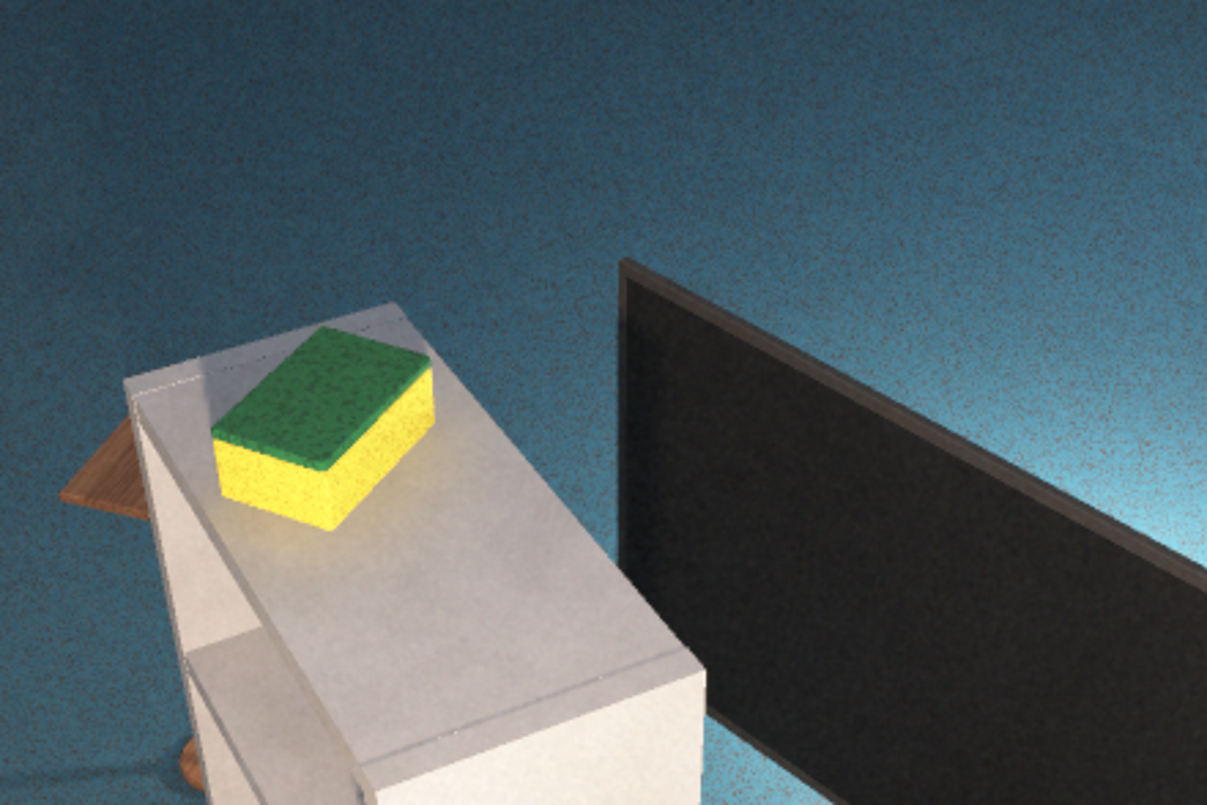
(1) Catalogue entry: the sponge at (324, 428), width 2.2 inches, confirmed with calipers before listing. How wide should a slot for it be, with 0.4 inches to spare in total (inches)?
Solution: 2.6 inches
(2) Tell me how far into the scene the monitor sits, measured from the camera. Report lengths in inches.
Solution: 36.5 inches
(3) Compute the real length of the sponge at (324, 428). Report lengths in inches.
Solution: 3.2 inches
